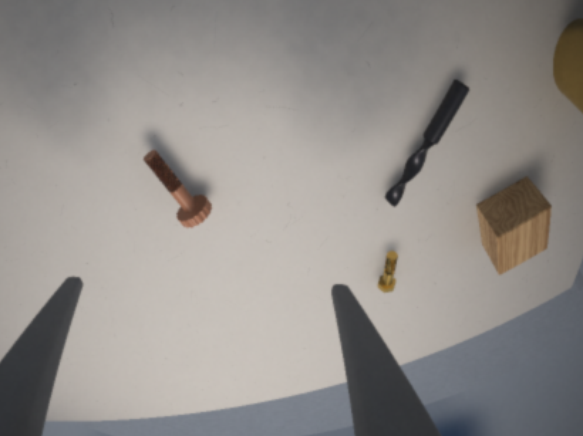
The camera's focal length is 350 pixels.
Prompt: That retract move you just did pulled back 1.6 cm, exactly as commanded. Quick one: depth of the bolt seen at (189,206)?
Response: 17.1 cm

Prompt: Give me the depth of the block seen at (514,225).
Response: 18.8 cm

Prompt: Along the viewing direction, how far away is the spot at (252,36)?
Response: 13.1 cm

